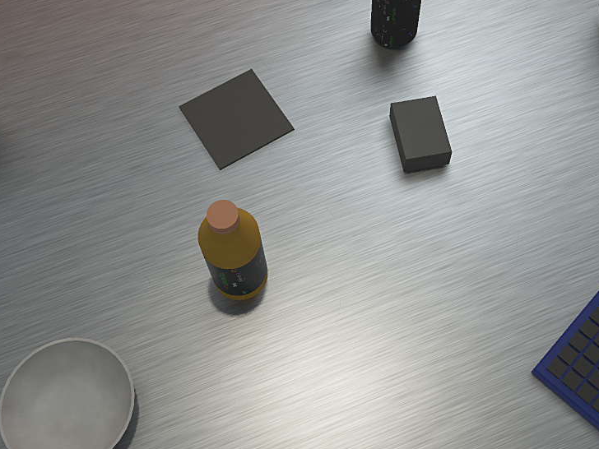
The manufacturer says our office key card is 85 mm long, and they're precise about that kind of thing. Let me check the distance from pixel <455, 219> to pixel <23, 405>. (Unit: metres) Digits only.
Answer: 0.503
